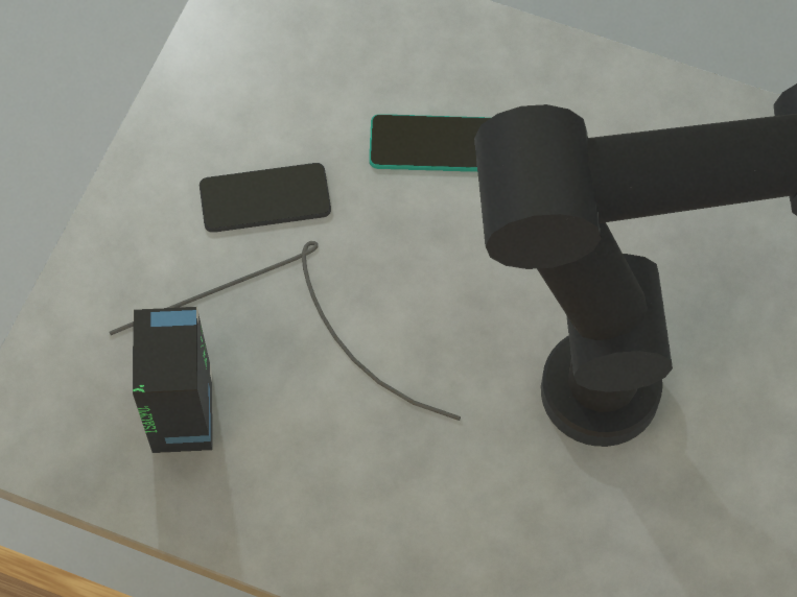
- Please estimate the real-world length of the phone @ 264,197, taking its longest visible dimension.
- about 0.15 m
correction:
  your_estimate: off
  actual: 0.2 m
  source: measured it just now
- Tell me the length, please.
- 0.2 m
